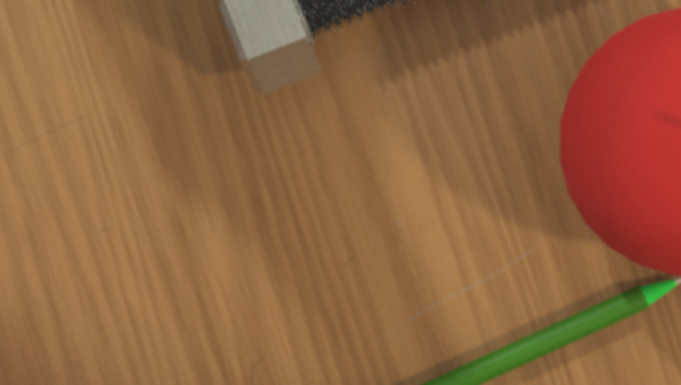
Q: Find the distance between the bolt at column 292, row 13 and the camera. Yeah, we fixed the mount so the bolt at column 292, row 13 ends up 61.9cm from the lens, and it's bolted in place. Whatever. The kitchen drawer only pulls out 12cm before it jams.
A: 61.9cm
